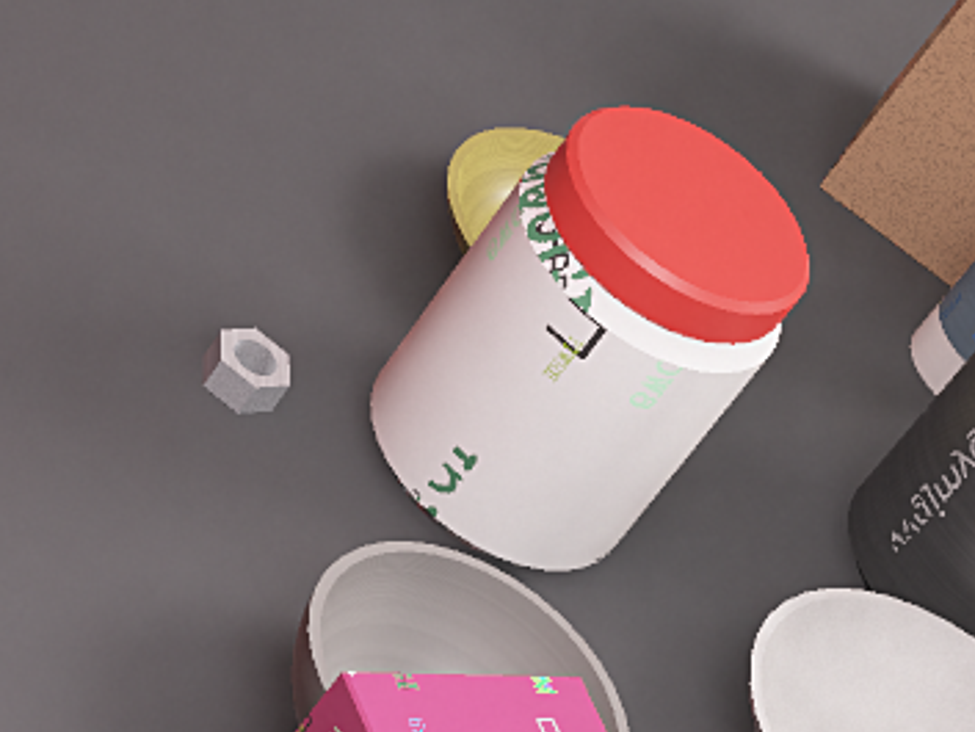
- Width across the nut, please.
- roughly 2.1 centimetres
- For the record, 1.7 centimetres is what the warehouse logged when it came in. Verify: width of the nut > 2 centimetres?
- no
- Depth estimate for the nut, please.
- The depth is 77.1 centimetres.
